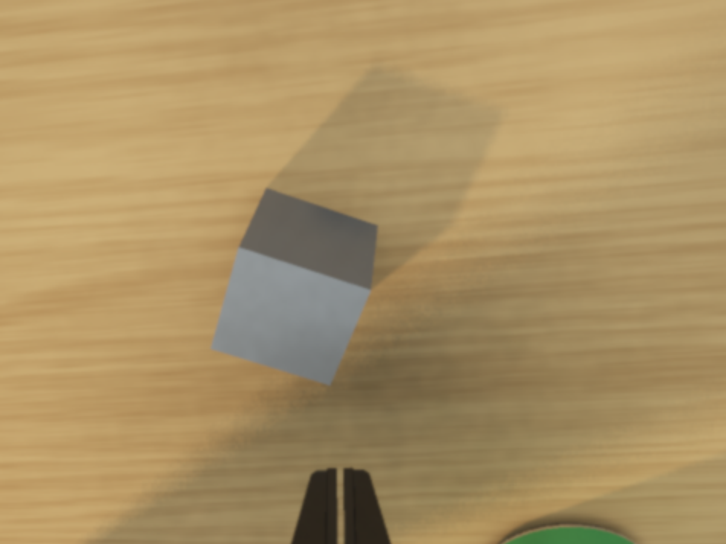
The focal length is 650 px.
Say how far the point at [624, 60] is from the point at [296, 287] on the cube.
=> approx. 0.09 meters
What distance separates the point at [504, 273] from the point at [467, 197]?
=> approx. 0.03 meters
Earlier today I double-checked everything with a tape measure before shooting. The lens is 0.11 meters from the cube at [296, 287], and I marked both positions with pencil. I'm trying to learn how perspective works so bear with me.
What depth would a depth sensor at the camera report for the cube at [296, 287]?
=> 0.11 meters
